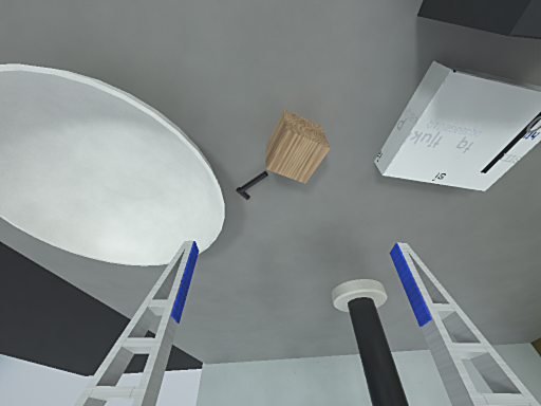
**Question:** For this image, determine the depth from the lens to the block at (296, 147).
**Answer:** The block at (296, 147) is at a depth of 169 millimeters.

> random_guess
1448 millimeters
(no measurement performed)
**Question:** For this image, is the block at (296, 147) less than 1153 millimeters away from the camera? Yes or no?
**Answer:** Yes

